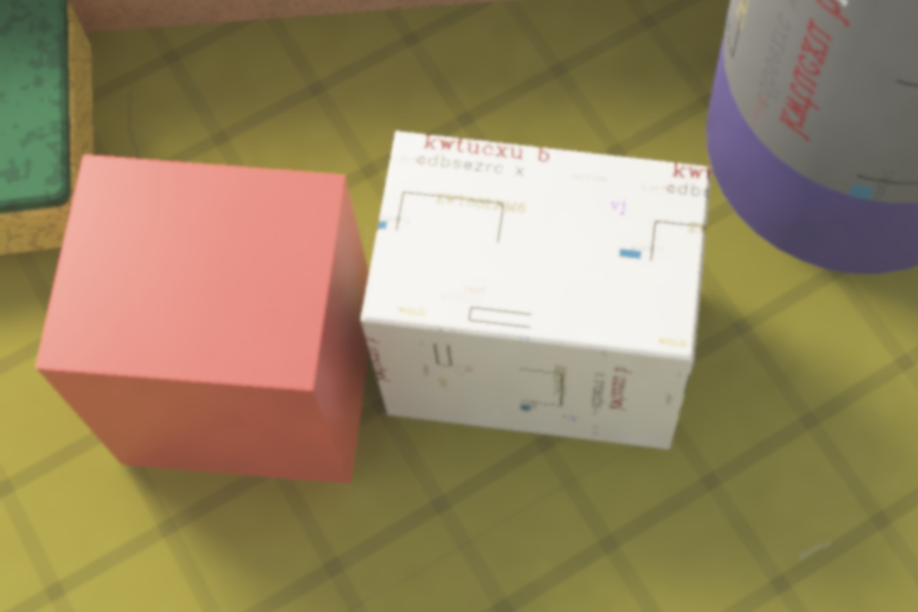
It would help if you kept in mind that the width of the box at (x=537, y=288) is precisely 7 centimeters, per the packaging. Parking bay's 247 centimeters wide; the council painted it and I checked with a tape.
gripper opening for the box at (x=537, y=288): 7 centimeters.
